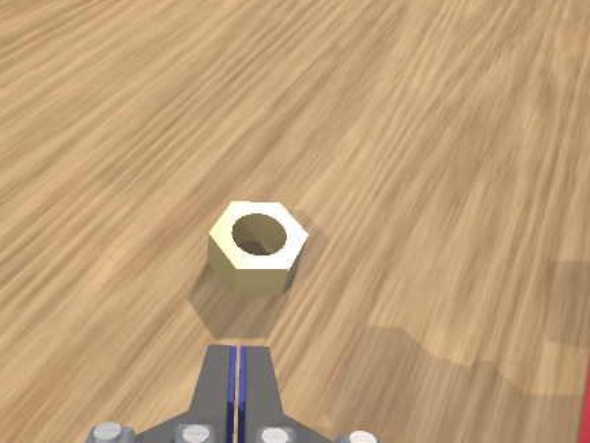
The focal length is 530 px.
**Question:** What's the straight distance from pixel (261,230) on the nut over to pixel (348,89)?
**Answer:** 149 millimeters

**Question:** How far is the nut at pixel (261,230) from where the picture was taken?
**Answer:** 250 millimeters

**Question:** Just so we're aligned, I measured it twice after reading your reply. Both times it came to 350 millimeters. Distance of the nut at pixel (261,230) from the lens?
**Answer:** 350 millimeters

